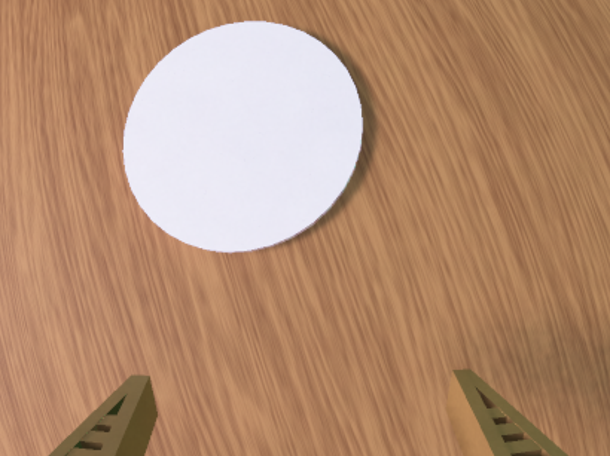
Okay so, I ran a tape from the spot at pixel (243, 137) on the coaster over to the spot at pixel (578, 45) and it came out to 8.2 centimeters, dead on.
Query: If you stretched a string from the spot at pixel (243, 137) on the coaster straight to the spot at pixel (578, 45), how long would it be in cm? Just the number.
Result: 8.2
